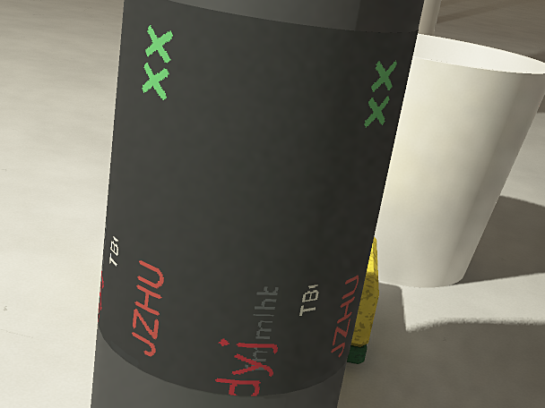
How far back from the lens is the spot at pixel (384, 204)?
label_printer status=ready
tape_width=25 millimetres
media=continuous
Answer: Depth: 314 millimetres.
